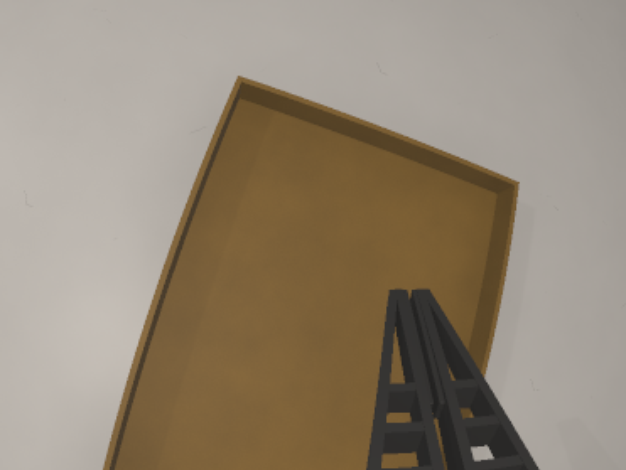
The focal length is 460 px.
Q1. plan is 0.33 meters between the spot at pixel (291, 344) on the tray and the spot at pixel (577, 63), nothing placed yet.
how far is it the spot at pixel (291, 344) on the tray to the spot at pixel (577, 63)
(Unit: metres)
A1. 0.3 meters

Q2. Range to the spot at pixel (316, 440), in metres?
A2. 0.21 meters

